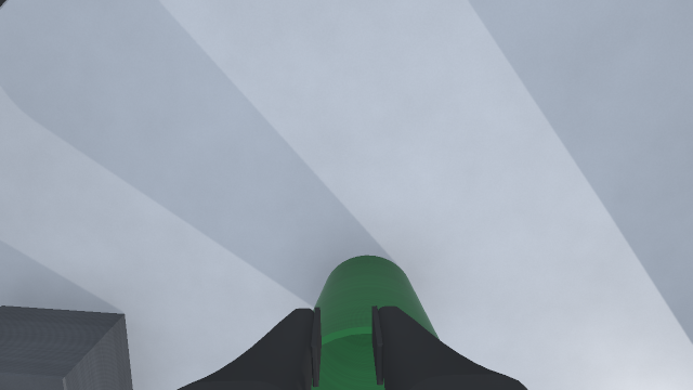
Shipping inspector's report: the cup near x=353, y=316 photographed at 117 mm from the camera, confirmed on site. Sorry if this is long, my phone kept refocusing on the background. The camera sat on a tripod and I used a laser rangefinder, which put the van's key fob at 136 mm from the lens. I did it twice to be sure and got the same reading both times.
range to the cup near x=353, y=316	117 mm
